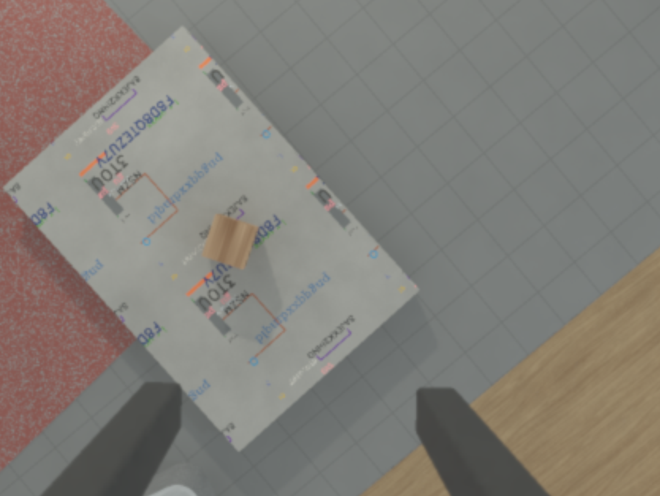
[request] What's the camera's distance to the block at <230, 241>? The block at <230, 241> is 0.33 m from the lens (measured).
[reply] 0.33 m.
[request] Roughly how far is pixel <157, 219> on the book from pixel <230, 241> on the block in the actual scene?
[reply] ~0.058 m.
